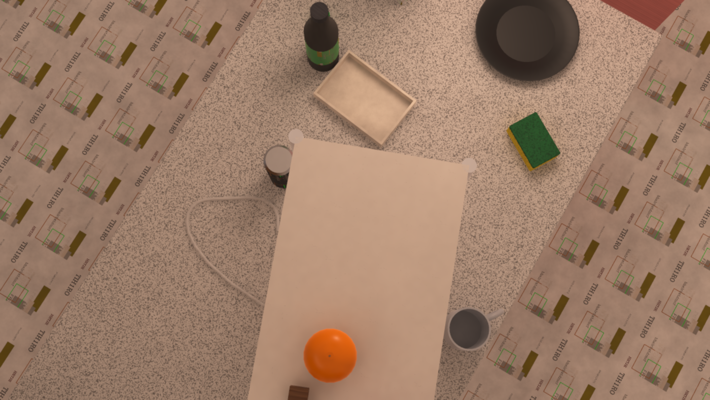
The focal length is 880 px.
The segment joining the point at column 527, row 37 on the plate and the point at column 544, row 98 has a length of 12 cm.
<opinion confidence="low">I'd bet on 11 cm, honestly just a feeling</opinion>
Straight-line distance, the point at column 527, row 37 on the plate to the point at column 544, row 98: 12 cm.
